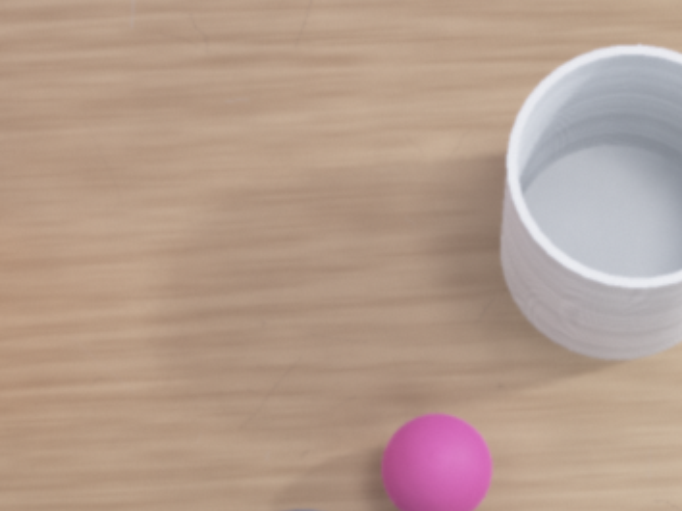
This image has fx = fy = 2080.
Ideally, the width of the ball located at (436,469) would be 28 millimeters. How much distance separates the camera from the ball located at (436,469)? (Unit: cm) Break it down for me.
True span ≈ 3.9 cm
Opposite edges: (397, 508), (475, 430)
Span in the image = √((475 − 397)² + (508 − 430)²) = 110 px
Depth = focal length × true span / span in the image = 2080 × 3.9 / 110 = 73.7 cm
